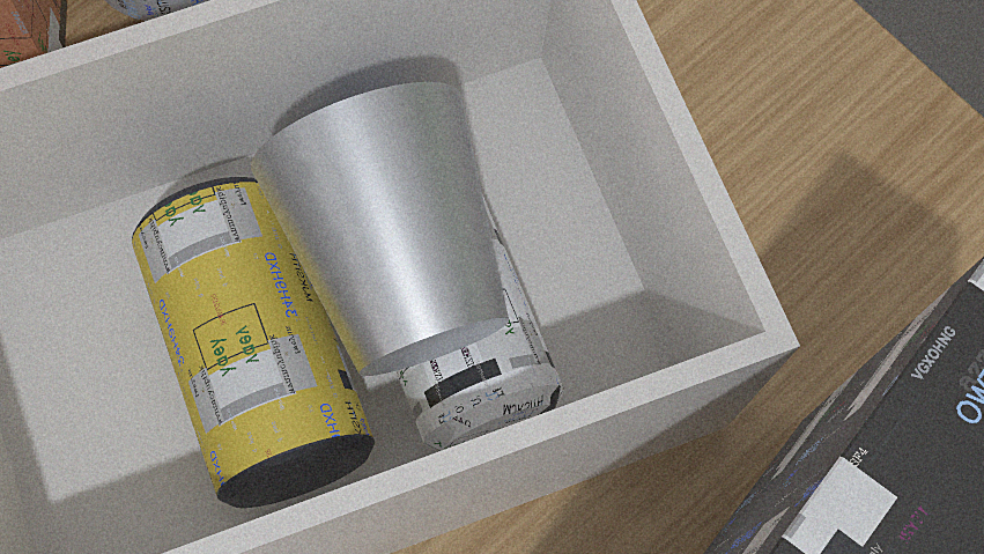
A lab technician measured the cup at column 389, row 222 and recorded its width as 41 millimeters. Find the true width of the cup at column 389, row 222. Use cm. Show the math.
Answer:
Actual size = 4.1 cm (as stated)
There's nothing to calculate: the width is 4.1 cm.
